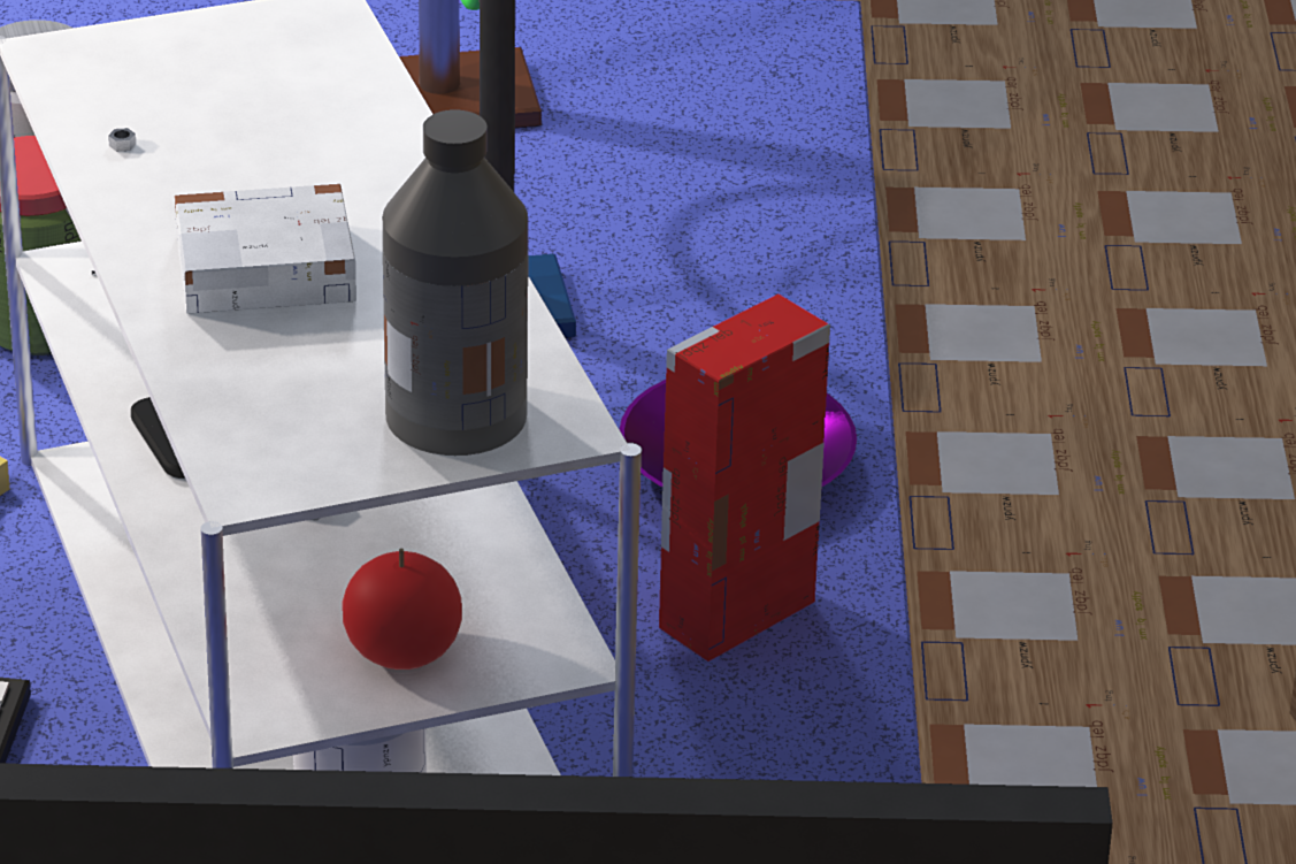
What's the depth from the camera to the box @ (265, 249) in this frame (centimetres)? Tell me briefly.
Somewhere near 212 cm.
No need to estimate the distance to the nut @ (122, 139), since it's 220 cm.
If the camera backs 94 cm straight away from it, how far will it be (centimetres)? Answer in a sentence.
That would be 314 cm.
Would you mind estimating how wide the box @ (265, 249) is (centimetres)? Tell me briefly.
8 cm wide.
